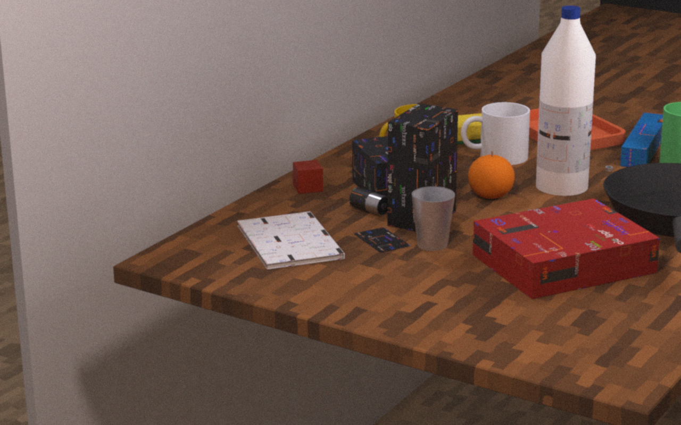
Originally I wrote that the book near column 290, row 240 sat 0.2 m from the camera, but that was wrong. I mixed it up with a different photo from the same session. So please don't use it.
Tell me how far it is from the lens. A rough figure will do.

The book near column 290, row 240 sits 2.3 m from the camera.

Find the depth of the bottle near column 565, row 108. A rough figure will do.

The range from the camera to the bottle near column 565, row 108 is 2.5 m.

